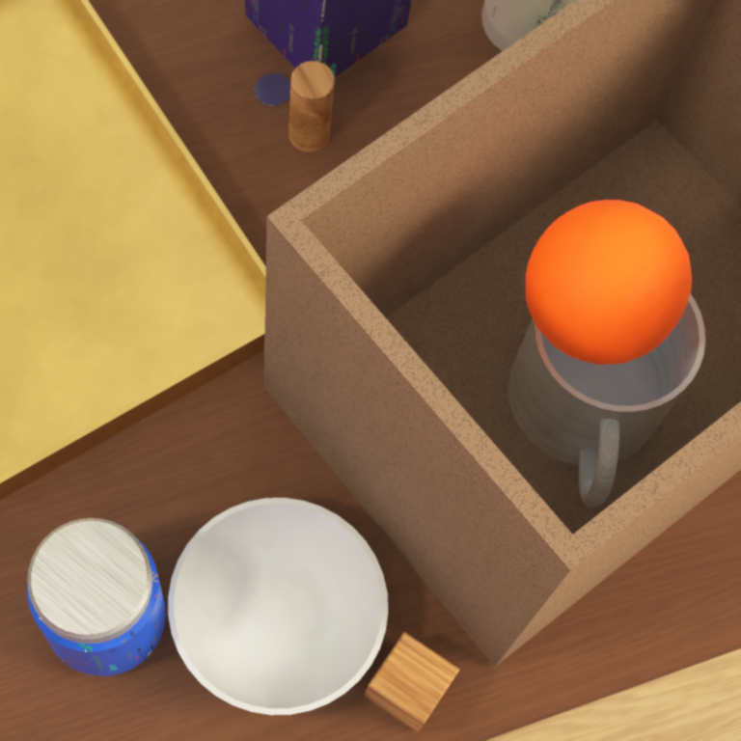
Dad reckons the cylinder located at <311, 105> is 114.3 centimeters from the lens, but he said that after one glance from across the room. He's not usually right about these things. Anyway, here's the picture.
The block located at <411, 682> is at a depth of 82.9 centimeters.
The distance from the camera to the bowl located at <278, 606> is 87.3 centimeters.
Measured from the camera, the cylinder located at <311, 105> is 92.1 centimeters away.
